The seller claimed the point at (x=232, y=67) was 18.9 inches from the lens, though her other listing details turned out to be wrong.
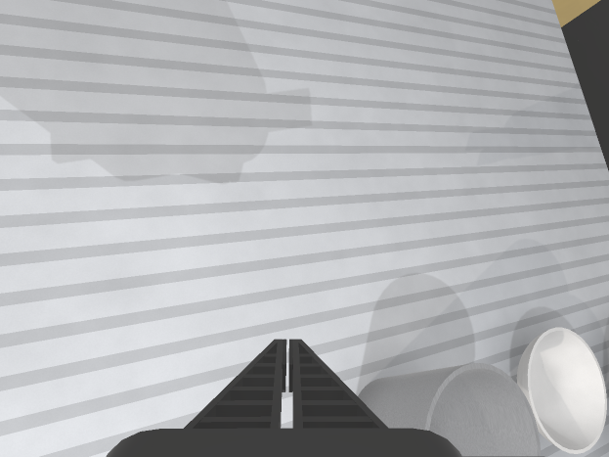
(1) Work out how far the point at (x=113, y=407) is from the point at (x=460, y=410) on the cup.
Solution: 9.3 inches.
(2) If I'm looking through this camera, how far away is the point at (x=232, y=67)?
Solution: 13.8 inches.
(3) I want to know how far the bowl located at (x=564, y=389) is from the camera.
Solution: 16.5 inches.
